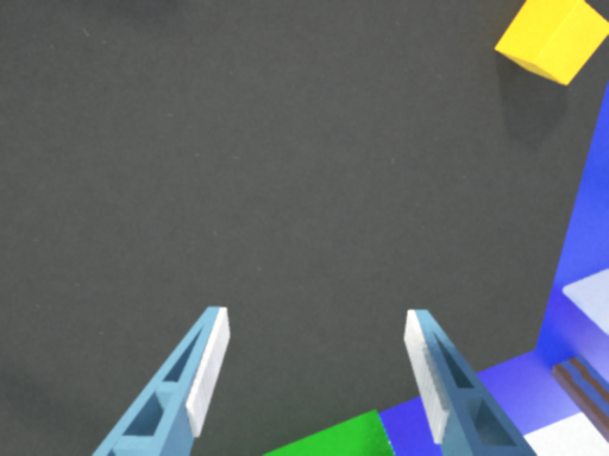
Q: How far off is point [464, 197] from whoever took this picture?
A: 17.4 inches
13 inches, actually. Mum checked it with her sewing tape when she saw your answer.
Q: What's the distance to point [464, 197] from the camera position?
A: 13 inches
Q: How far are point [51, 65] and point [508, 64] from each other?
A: 11.2 inches
